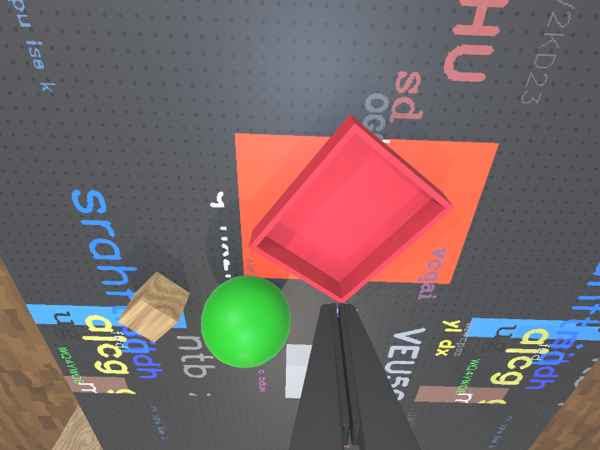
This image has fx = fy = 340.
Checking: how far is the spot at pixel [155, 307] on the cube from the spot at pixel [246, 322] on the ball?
8 centimetres.
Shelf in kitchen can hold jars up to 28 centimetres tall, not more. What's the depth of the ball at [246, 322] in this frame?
22 centimetres.
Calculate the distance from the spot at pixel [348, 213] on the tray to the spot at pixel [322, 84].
9 centimetres.
